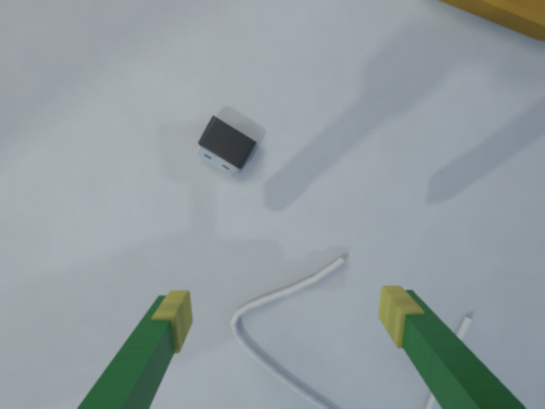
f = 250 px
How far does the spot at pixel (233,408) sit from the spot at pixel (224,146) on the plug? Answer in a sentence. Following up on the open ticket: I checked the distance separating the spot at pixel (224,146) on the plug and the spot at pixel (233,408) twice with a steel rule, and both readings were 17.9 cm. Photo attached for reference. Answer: It comes to 17.9 cm.
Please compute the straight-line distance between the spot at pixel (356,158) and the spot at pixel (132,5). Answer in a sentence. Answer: I get 13.4 cm.
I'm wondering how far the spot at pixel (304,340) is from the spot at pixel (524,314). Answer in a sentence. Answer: I get 14.7 cm.
